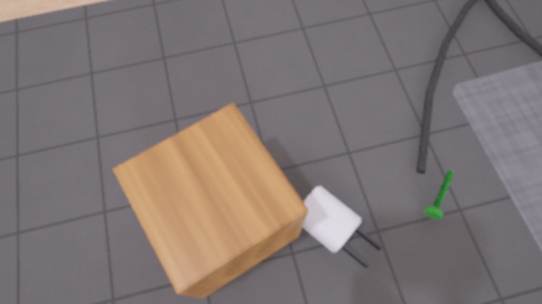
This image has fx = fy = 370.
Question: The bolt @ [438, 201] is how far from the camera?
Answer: about 8.6 in

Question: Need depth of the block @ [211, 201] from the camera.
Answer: about 6.2 in

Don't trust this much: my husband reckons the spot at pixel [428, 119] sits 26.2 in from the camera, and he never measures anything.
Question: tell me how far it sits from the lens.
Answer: about 9.5 in

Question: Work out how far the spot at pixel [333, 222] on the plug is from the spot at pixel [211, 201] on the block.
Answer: about 3 in

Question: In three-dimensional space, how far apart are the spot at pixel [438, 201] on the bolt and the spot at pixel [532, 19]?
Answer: about 6.7 in

